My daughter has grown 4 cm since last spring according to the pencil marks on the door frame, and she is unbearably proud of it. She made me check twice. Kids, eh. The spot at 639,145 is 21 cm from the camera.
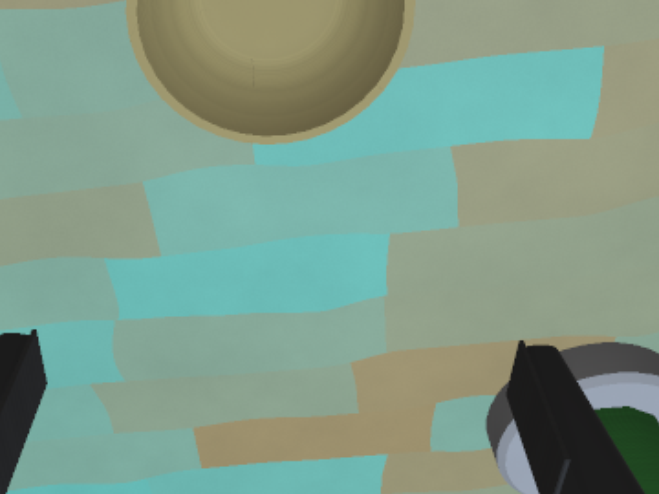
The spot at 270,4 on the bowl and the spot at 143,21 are 3 cm apart.
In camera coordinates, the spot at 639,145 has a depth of 21 cm.
